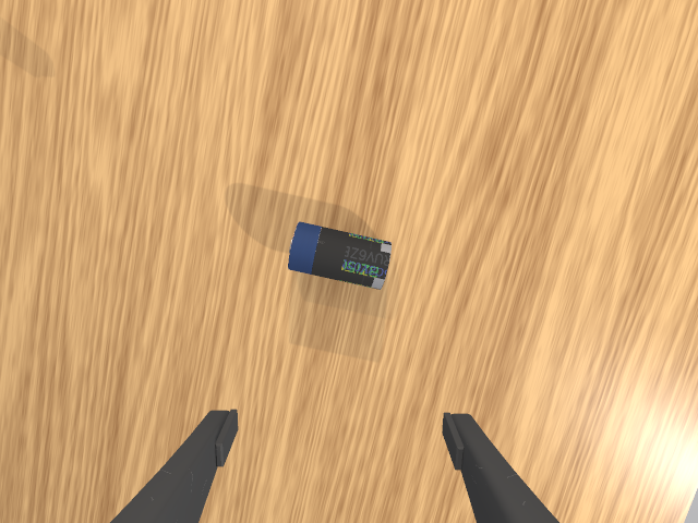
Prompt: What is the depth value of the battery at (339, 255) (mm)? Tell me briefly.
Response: Looks like 217 millimeters.

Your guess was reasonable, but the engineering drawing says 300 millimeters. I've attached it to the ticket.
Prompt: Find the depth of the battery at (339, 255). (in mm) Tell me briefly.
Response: The camera is 300 millimeters from the battery at (339, 255).

